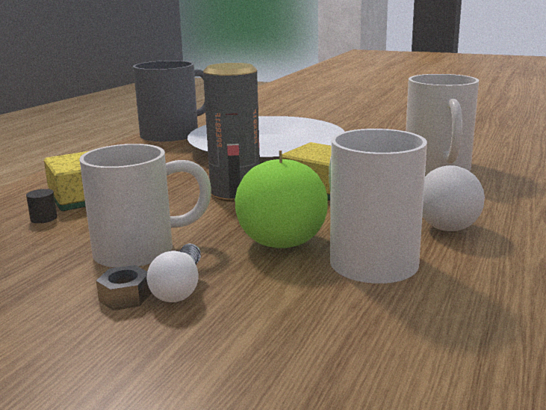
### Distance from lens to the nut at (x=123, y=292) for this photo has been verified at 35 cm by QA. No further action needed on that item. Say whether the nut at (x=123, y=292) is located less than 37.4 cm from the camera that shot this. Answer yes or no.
Yes.

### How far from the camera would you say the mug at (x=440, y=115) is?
54.1 cm.

